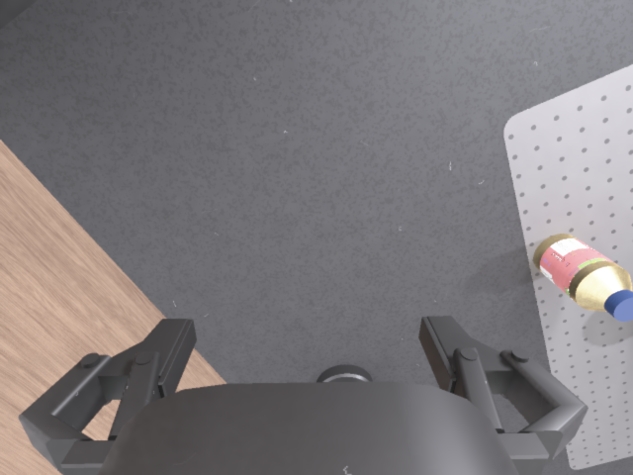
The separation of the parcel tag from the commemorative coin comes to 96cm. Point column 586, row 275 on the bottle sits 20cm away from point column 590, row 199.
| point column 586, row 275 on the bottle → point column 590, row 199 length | 20cm |
